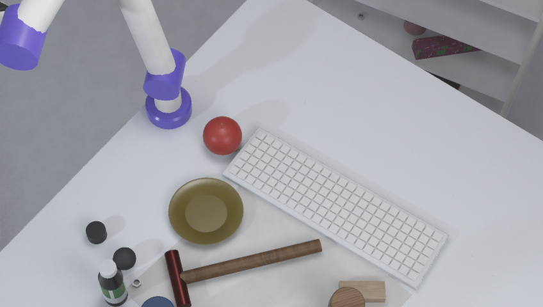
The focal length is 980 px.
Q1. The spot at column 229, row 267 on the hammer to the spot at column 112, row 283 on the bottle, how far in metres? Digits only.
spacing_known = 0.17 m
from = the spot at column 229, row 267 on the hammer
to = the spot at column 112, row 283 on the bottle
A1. 0.17

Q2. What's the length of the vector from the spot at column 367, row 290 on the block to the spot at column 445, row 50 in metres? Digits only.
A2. 0.86

